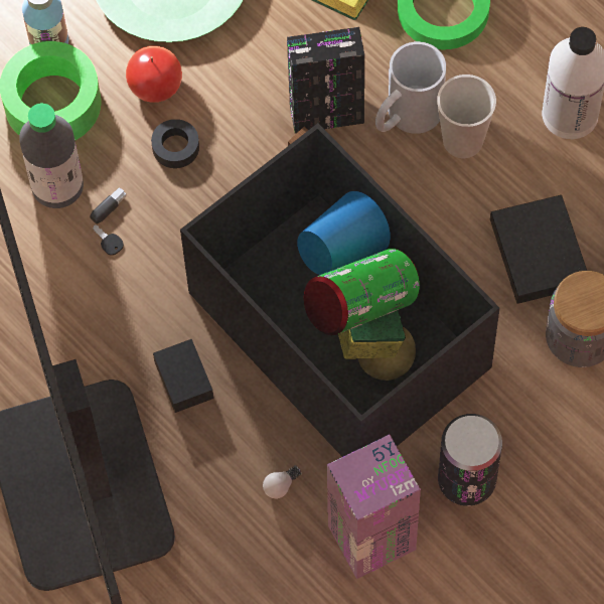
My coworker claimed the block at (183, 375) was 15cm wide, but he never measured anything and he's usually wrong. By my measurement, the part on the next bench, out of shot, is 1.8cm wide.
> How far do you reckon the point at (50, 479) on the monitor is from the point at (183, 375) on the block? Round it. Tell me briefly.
About 19cm apart.
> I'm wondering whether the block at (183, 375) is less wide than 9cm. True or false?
True.
